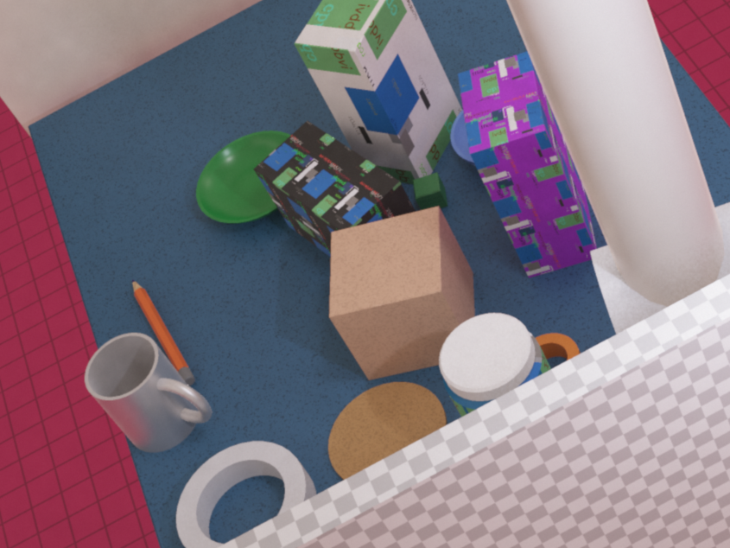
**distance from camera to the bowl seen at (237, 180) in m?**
1.636

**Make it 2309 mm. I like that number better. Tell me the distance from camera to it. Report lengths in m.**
1.636

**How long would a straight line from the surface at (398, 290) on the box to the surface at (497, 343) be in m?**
0.143

